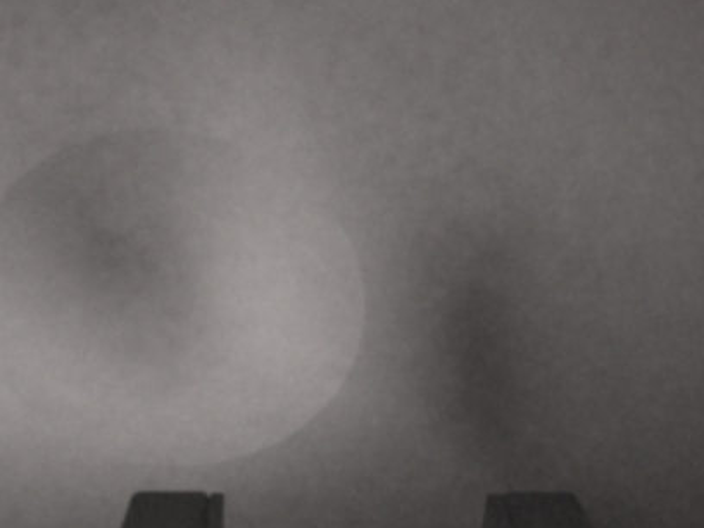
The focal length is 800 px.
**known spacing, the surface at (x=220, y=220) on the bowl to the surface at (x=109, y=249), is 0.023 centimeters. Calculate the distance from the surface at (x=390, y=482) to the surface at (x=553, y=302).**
4.2 centimeters.

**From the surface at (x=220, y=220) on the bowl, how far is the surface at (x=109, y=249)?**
I think there's been a mix-up: it looks like 1.7 centimeters, not 0.023 centimeters.

